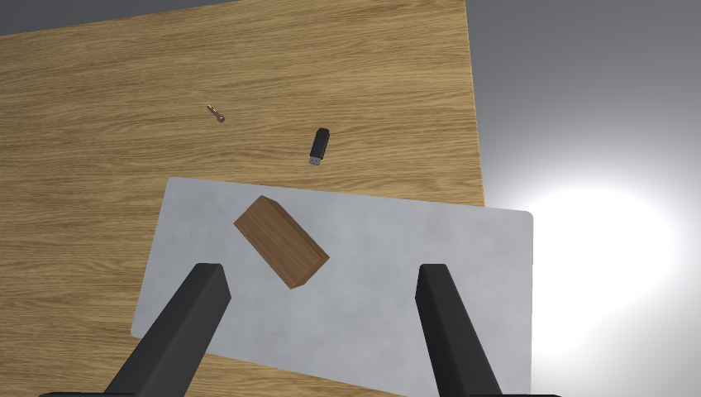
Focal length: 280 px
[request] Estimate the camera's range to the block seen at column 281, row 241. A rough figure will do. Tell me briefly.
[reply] I'd say 12 inches.
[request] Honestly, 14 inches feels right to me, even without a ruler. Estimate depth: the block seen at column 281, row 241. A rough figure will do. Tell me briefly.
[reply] Looks like 12 inches.
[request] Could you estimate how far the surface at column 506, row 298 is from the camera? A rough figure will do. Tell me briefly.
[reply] It's about 12 inches away.
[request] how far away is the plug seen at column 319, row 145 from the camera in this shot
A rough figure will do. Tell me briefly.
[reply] About 14 inches.
